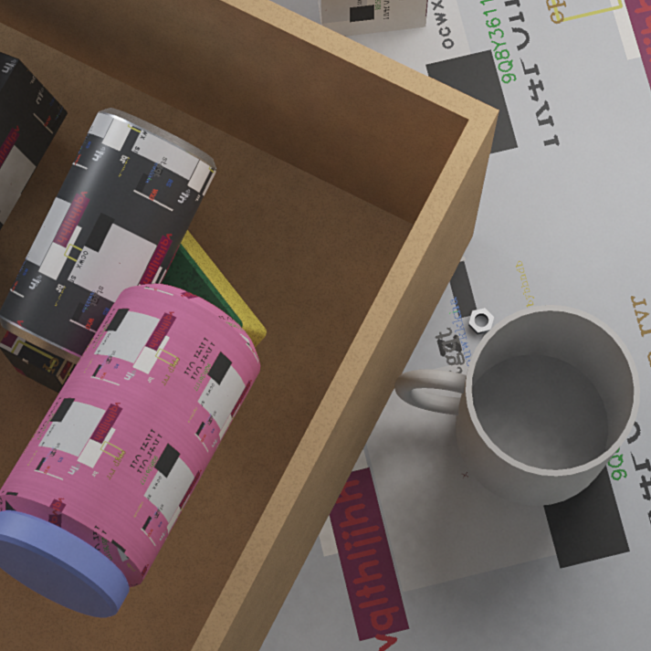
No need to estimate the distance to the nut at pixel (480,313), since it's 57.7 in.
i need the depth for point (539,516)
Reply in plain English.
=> 56.6 in.
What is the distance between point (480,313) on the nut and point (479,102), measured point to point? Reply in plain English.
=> I get 11.5 in.
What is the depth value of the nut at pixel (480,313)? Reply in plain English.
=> That's given as 57.7 in.
